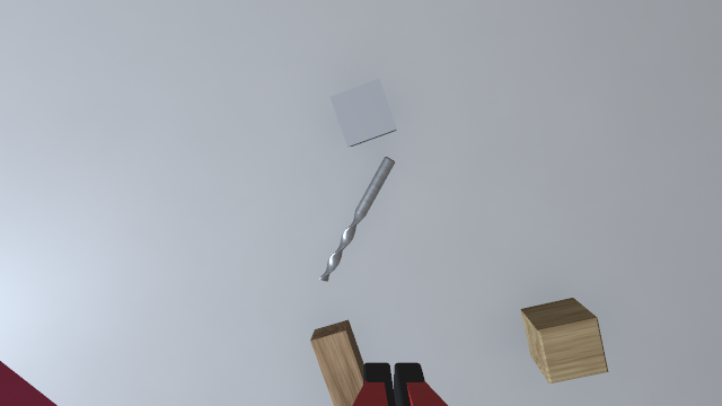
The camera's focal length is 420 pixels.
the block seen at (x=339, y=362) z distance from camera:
27 centimeters.
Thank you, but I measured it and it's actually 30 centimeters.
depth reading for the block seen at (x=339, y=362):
30 centimeters.
